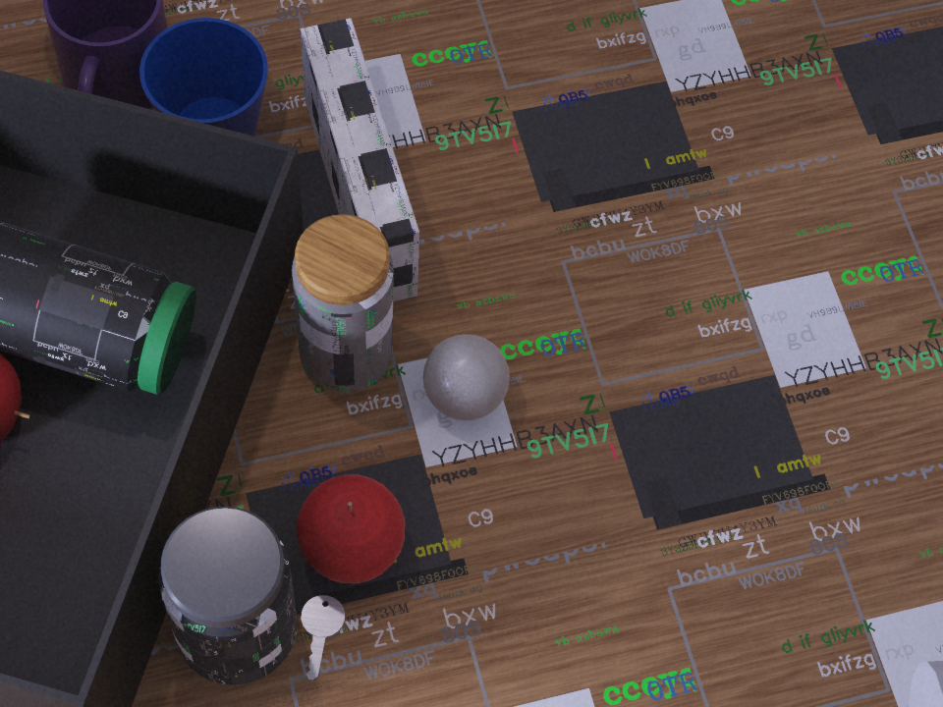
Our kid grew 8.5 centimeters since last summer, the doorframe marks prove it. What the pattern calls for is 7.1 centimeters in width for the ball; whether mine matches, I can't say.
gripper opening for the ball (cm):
5.5
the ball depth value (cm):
121.5
